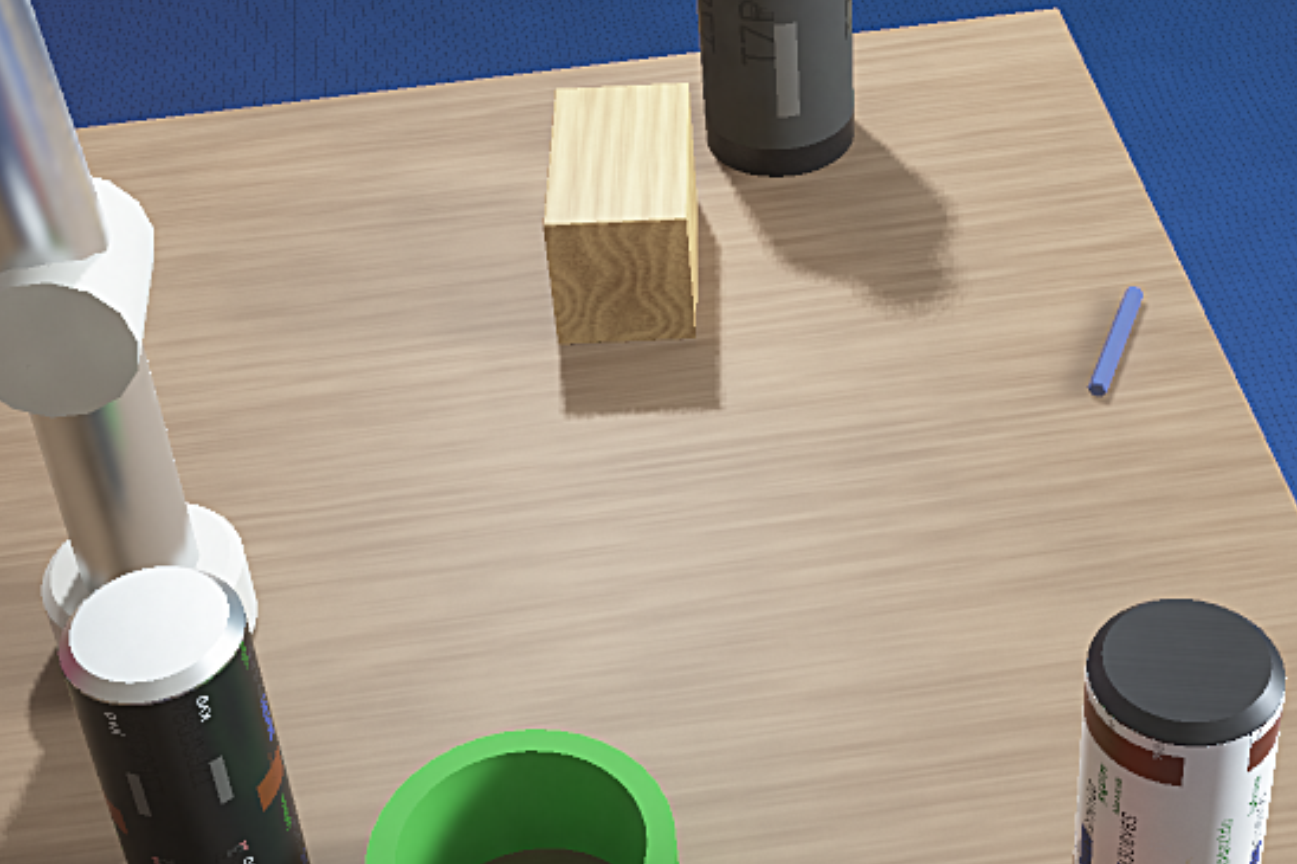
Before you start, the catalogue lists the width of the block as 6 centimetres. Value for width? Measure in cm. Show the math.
Physical span = 6.0 cm (from the question)
So the width is 6.0 cm.
